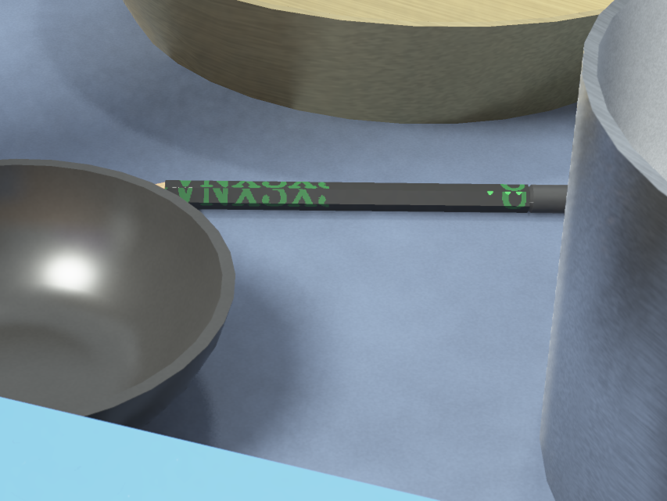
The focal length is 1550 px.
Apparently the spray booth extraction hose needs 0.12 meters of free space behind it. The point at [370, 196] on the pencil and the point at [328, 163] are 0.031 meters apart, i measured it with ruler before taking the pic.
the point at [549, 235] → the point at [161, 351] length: 0.127 meters
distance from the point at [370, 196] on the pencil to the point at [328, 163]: 0.031 meters
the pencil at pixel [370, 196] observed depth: 0.445 meters
